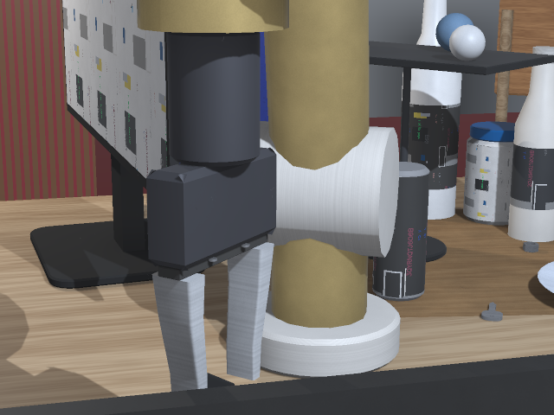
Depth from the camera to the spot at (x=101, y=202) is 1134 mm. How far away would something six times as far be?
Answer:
6804 mm
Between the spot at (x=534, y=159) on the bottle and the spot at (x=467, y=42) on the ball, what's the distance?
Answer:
196 mm
